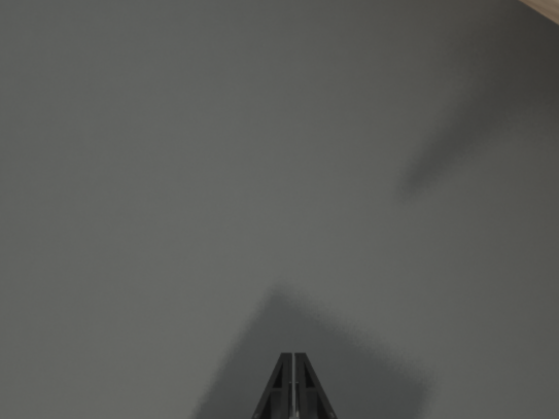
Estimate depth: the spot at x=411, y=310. around 249 mm
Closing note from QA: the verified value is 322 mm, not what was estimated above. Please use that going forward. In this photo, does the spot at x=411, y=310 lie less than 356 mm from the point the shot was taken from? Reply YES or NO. YES
